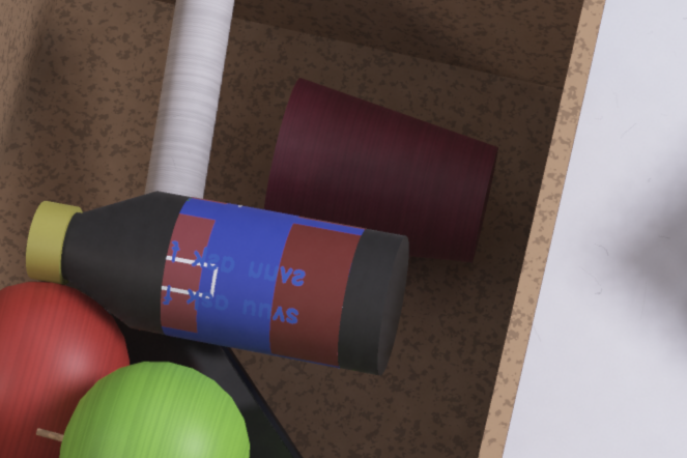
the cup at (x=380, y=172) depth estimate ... 108.3 cm
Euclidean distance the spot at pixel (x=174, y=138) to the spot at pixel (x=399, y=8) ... 14.2 cm
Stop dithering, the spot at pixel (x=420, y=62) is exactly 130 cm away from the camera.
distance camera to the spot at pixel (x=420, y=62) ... 130 cm
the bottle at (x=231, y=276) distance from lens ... 100.7 cm
